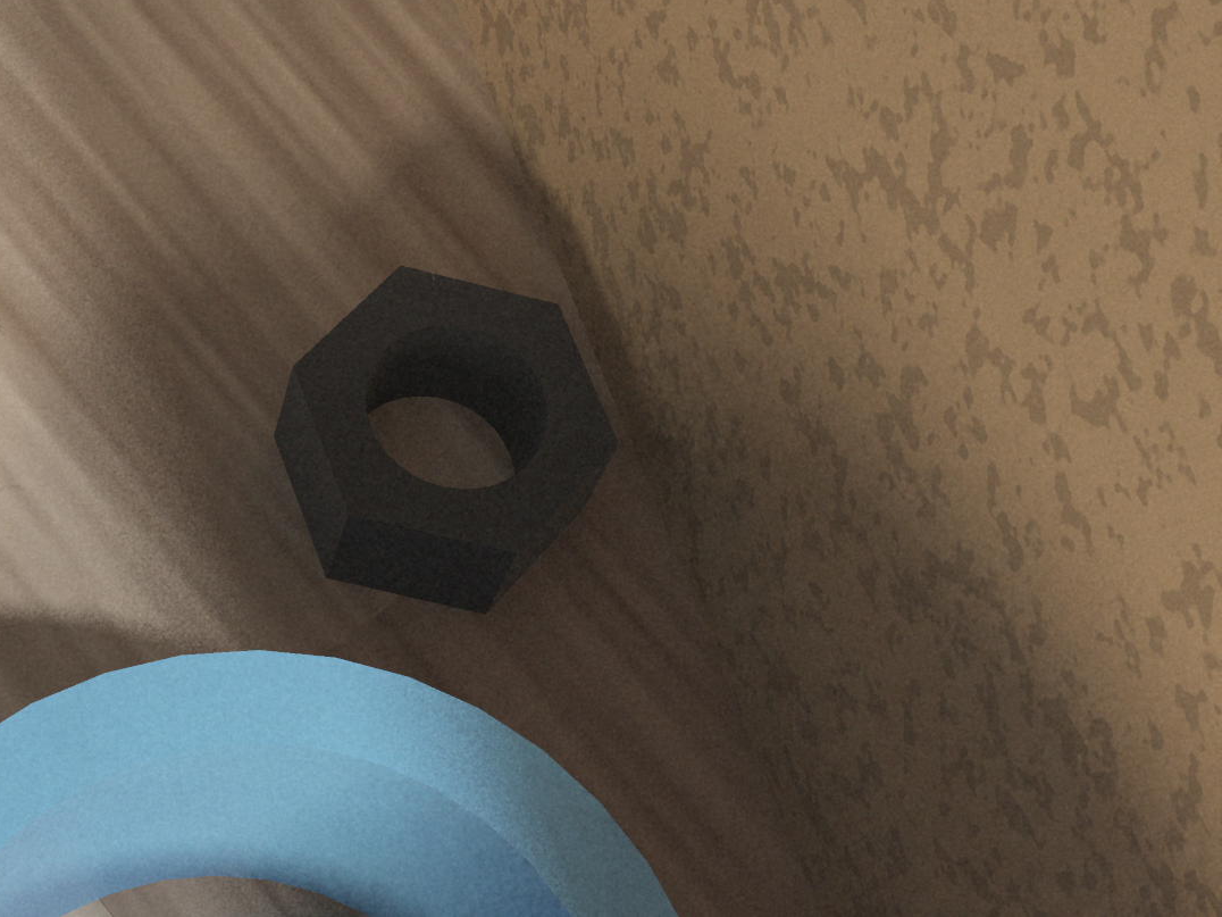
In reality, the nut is 4.3 cm wide.
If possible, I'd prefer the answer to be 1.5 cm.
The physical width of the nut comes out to 4.3 cm.
